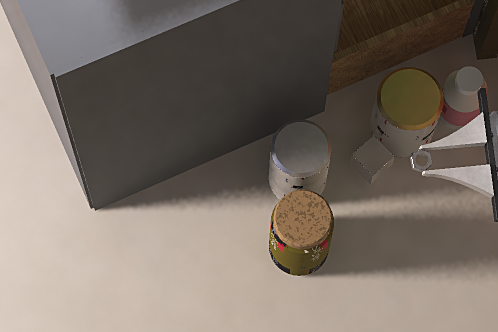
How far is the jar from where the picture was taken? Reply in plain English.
The distance between the lens and the jar is 1.78 metres.
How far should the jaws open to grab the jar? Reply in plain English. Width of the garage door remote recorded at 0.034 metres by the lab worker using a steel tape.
For the jar, the width is 0.06 metres.
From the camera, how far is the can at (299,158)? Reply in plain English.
The camera is separated from the can at (299,158) by 1.82 metres.
